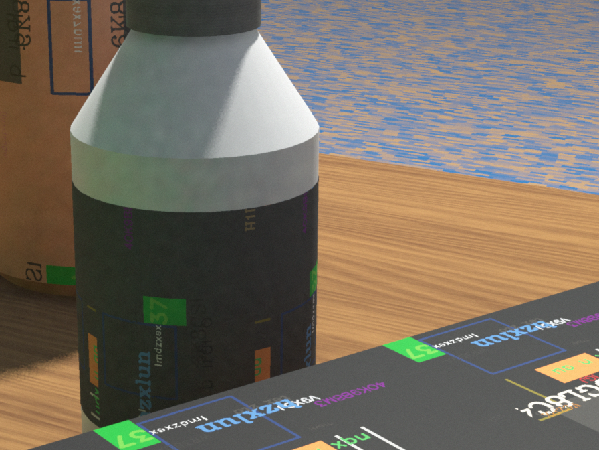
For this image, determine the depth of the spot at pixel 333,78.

381.3 centimetres

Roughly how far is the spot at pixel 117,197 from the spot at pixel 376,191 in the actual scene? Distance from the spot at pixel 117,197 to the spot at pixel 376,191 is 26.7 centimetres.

26.7 centimetres

